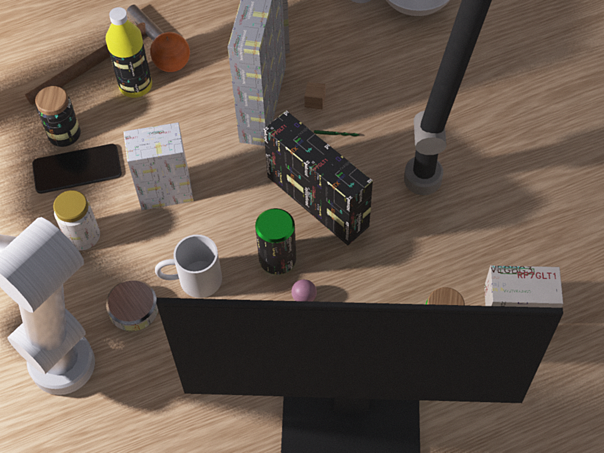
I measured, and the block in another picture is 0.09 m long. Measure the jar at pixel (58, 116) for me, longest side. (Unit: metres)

0.12

